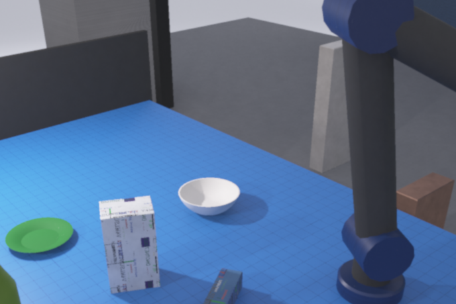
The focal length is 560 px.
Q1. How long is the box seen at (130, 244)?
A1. 175 mm.

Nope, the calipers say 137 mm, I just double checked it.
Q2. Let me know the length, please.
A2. 137 mm.

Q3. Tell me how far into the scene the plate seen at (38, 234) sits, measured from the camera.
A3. 964 mm.

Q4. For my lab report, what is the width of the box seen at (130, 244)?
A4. 72 mm.

